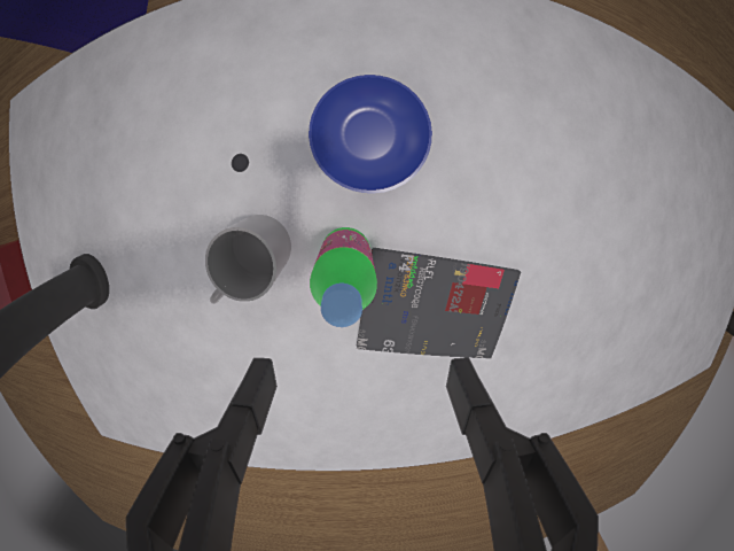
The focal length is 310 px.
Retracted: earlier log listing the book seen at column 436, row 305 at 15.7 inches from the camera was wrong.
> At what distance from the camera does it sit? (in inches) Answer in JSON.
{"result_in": 15.1}
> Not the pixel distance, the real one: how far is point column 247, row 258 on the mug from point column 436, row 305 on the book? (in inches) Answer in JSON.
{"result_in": 9.6}
